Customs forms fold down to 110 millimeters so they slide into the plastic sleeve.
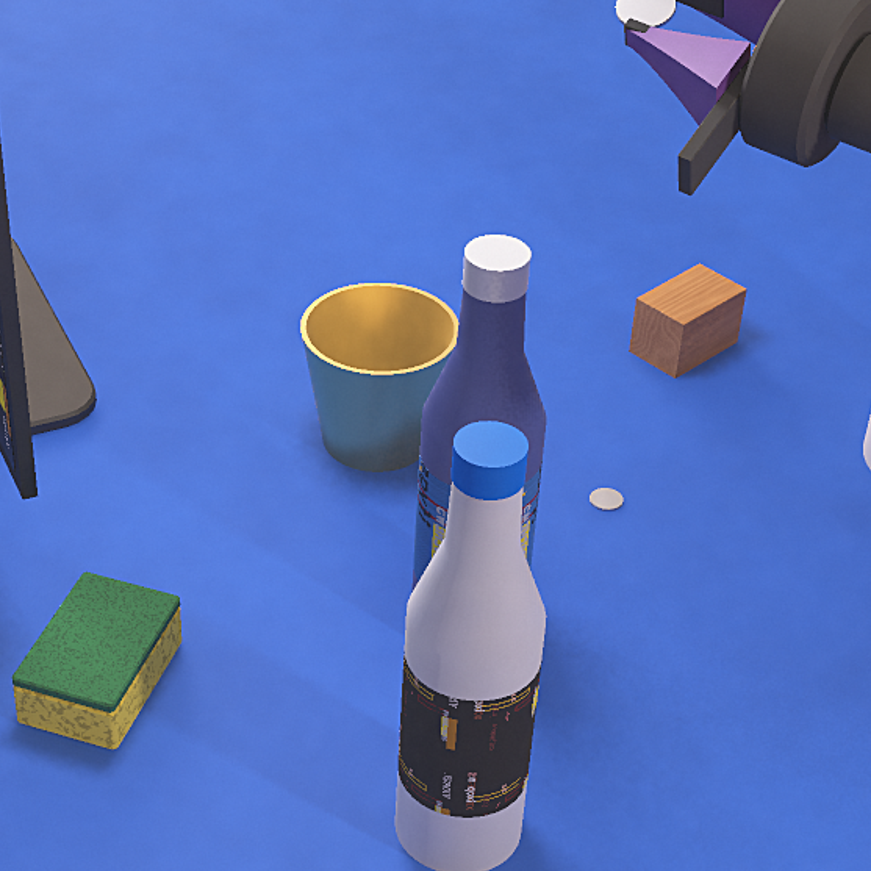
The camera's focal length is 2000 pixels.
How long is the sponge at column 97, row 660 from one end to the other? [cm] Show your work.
Distance from the camera ≈ 100.8 cm
Edge pixels: (53, 731), (140, 587)
Apparent size = sqrt((140 - 53)^2 + (731 - 587)^2) = 168 px
Actual size = distance from the camera * apparent size / focal length = 100.8 * 168 / 2000 = 8.5 cm
